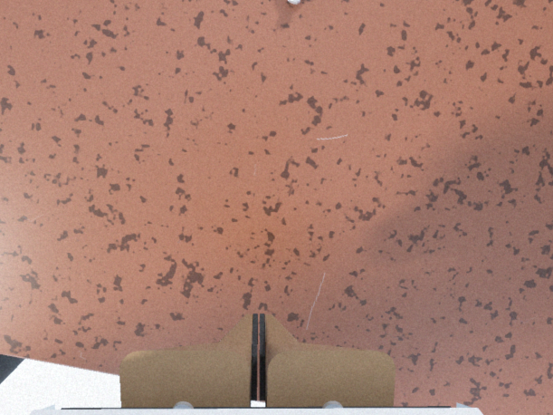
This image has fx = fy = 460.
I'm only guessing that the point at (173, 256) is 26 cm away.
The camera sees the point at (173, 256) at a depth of 21.3 cm.
